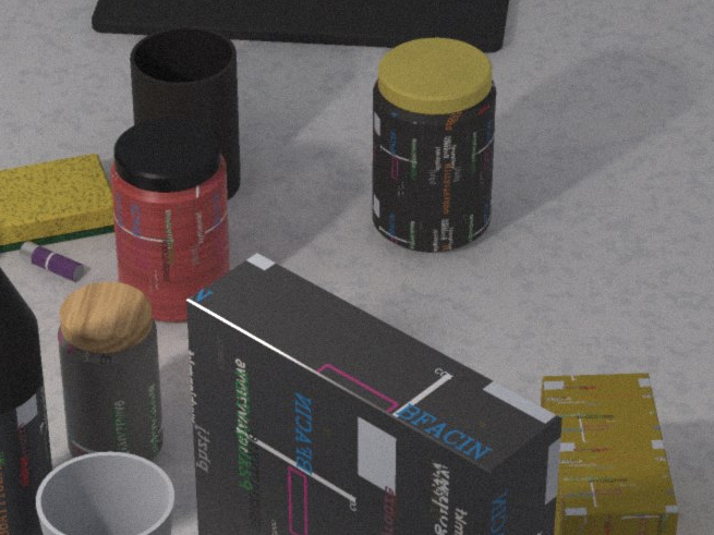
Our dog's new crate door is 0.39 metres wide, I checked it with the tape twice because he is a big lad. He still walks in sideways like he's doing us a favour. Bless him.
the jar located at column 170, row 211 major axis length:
0.14 metres
